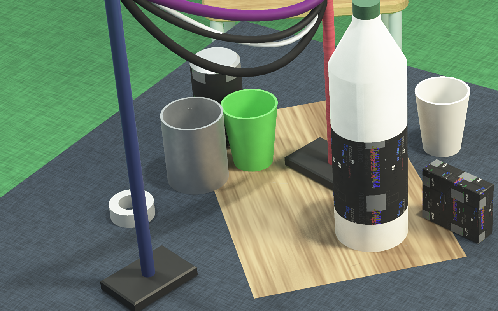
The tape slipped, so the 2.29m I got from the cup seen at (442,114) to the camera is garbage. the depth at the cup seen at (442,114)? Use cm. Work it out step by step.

Real size ~ 5.9 cm
Edge pixels: (418, 116), (465, 116)
Size in the image = 465 - 418 = 47 px
Focal length ~ 1440 px
Depth = focal length * real size / size in the image = 1440 * 5.9 / 47 = 180.8 cm
